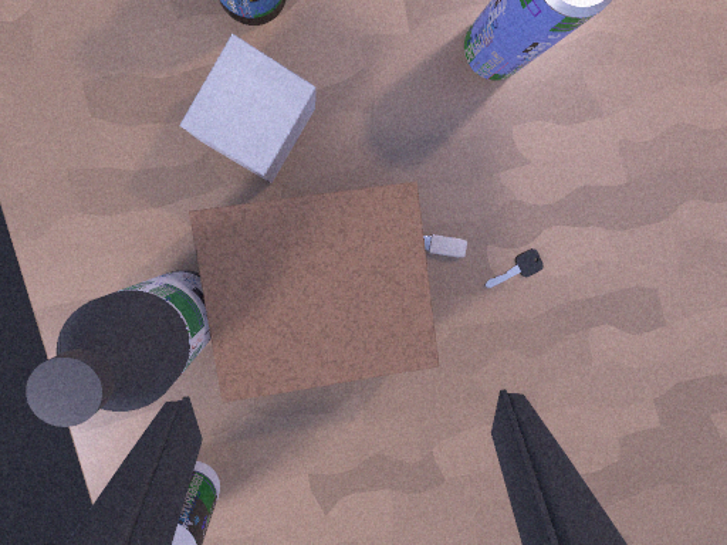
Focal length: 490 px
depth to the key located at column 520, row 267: 0.42 m
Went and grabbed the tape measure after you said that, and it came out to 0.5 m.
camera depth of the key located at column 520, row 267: 0.5 m
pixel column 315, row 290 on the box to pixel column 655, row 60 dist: 0.42 m
